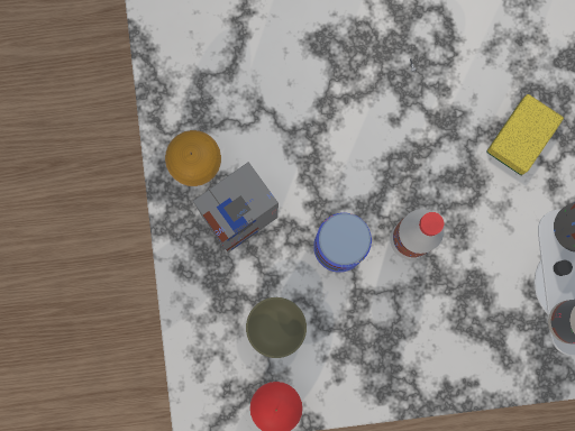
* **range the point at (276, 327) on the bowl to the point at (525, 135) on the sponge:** 1.5 feet.
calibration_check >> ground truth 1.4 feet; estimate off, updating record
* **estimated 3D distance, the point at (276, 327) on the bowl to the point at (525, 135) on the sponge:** 1.4 feet.
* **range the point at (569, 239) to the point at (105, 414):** 3.5 feet.
